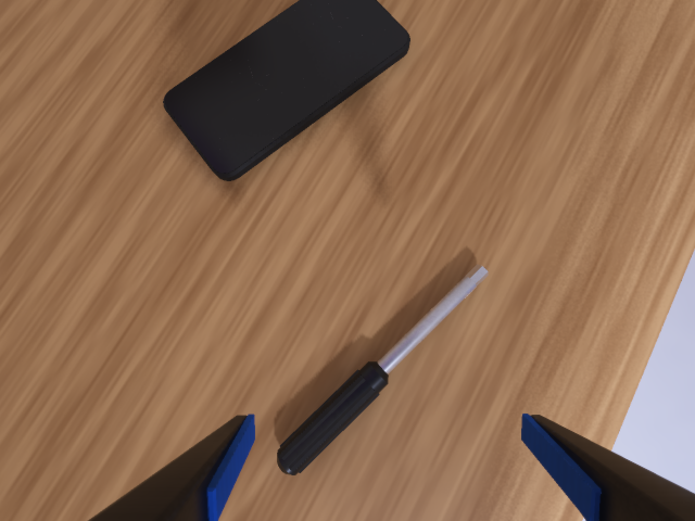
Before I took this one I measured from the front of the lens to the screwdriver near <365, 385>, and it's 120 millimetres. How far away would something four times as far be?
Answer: 480 millimetres
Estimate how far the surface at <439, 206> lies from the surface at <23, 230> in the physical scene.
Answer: ~187 millimetres
